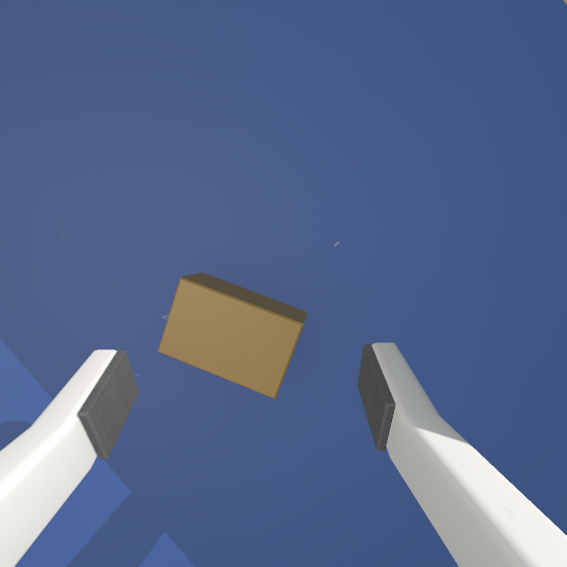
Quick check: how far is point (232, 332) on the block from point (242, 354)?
0.8 centimeters
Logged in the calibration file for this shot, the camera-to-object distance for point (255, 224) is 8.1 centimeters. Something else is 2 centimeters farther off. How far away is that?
10.1 centimeters
